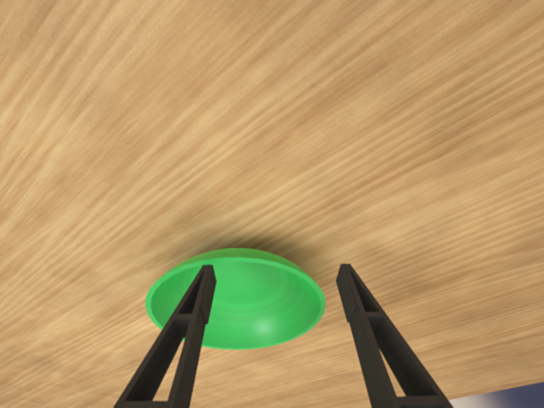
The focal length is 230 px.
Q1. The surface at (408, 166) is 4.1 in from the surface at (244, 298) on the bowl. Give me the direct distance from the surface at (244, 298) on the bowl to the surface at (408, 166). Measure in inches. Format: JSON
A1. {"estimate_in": 4.1}

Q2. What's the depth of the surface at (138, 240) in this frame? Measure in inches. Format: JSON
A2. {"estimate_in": 4}

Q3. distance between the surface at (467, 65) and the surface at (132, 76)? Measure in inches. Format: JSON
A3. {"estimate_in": 3.7}

